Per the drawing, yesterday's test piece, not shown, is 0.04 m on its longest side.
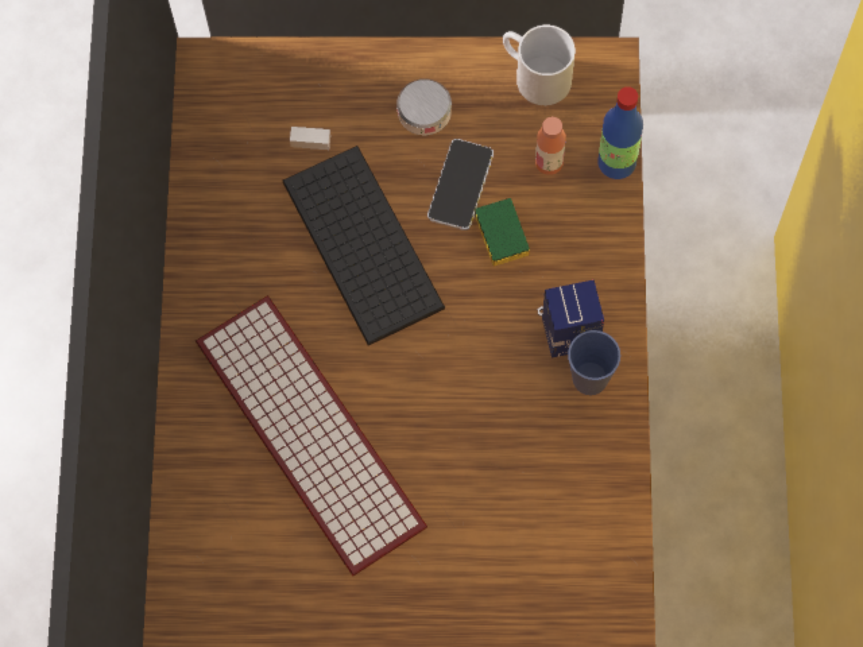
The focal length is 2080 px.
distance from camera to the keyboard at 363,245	3.17 m.
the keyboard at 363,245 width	0.13 m.
